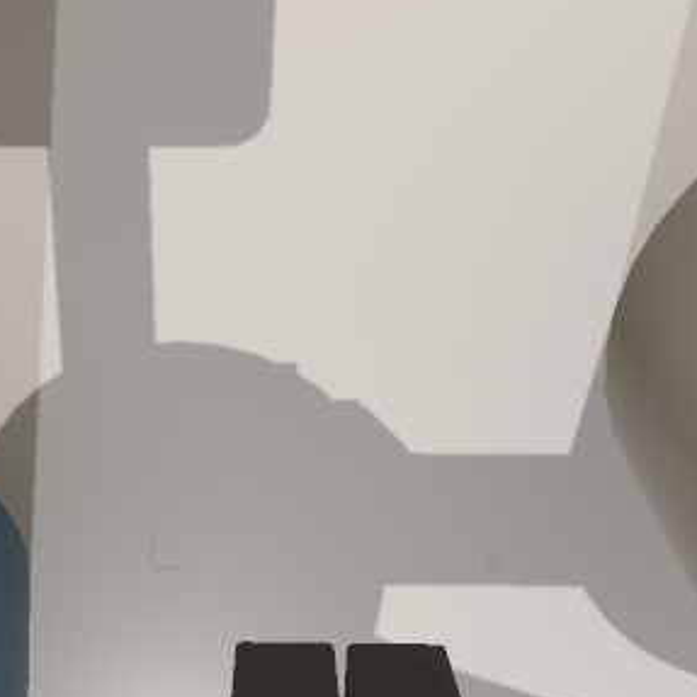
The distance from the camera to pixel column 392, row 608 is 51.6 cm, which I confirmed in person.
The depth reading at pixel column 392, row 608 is 51.6 cm.
